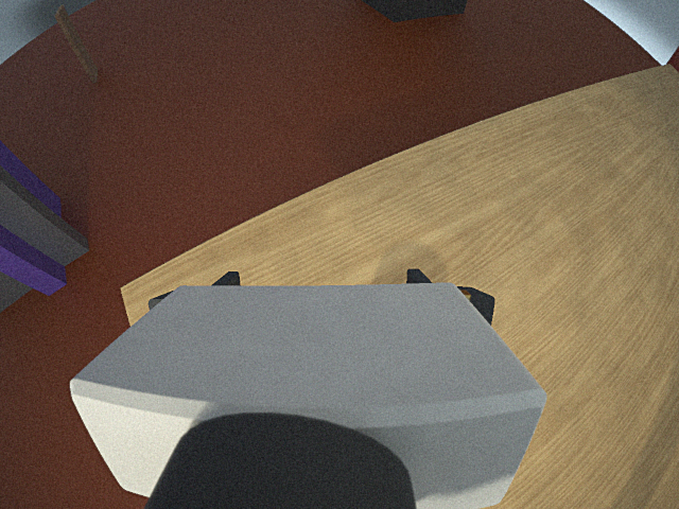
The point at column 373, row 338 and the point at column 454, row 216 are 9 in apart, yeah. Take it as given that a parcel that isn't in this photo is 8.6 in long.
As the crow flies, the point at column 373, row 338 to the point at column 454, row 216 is 9 in.
